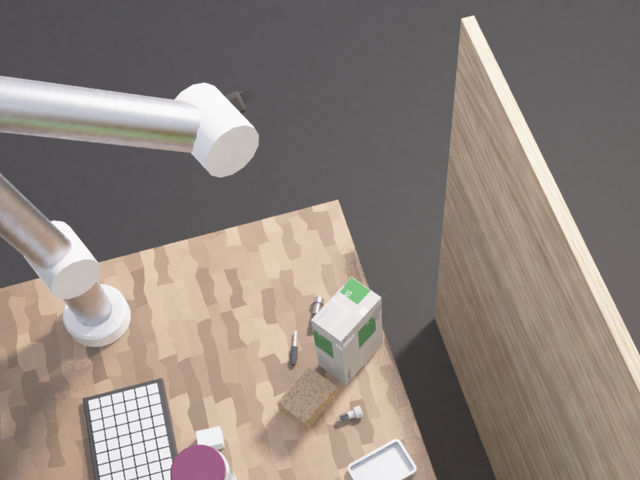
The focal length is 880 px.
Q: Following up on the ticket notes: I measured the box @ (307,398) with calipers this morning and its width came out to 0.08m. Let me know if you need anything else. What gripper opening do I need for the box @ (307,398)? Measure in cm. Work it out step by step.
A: Actual size ≈ 8.0 cm (from the question)
No estimate is needed, so the answer is 8.0 cm.
